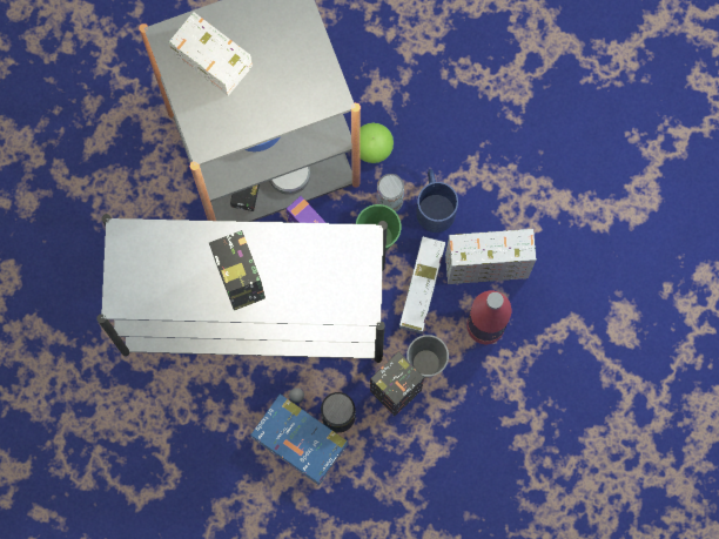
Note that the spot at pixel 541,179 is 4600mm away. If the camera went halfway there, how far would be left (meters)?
2.3m
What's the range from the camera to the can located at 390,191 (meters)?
4.45m
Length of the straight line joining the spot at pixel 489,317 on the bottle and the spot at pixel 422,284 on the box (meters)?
0.25m
